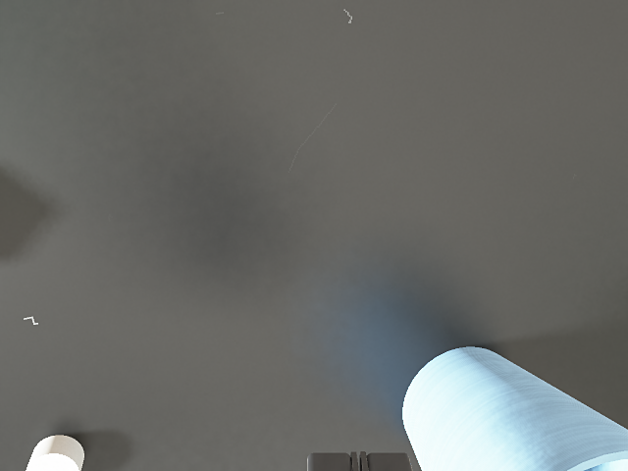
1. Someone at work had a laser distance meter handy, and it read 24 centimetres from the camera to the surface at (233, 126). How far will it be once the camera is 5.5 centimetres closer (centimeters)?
18.5 centimetres
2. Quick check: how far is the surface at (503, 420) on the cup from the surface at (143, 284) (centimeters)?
15.1 centimetres
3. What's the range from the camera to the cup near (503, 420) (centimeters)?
22 centimetres
